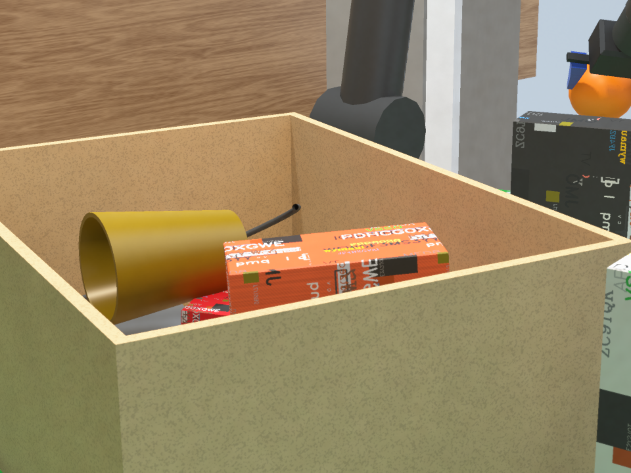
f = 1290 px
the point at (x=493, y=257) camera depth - 81.7 cm
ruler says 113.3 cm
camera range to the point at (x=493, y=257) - 113.3 cm
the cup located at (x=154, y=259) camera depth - 110.8 cm
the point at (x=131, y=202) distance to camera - 137.1 cm
